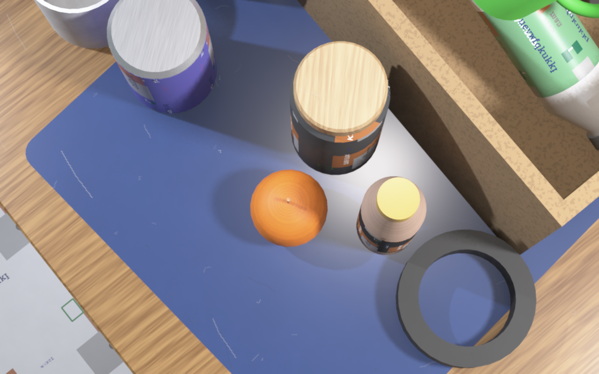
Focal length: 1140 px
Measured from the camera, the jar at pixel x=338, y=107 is 79.1 cm away.
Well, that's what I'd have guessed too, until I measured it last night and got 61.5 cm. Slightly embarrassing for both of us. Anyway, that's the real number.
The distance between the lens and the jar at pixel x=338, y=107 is 61.5 cm.
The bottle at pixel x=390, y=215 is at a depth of 61.7 cm.
